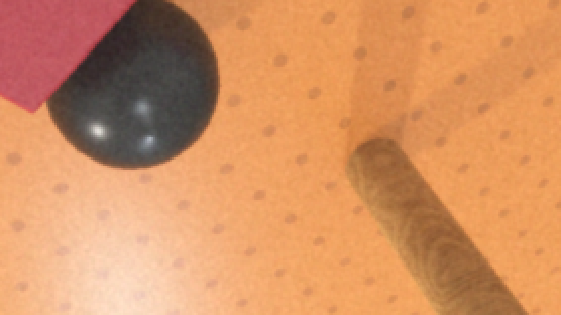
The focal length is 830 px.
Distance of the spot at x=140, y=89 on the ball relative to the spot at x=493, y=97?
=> The Euclidean distance from the spot at x=140, y=89 on the ball to the spot at x=493, y=97 measures 144 mm.
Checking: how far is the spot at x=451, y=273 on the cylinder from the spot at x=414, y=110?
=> Measured point to point, the spot at x=451, y=273 on the cylinder and the spot at x=414, y=110 are 63 mm apart.
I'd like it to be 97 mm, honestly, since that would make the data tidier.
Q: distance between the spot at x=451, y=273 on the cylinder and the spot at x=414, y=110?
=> Measured point to point, the spot at x=451, y=273 on the cylinder and the spot at x=414, y=110 are 63 mm apart.
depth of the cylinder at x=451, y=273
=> The cylinder at x=451, y=273 sits 231 mm from the camera.
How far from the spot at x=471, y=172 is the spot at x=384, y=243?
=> The distance from the spot at x=384, y=243 to the spot at x=471, y=172 is 40 mm.
